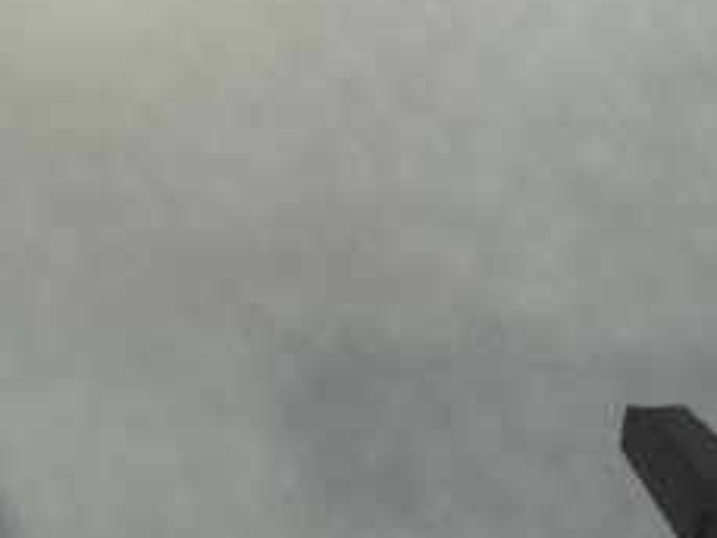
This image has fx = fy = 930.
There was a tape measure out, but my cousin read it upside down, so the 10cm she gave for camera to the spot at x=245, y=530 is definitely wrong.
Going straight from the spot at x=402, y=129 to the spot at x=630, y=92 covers 3.4cm.
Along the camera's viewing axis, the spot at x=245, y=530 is 17.4cm out.
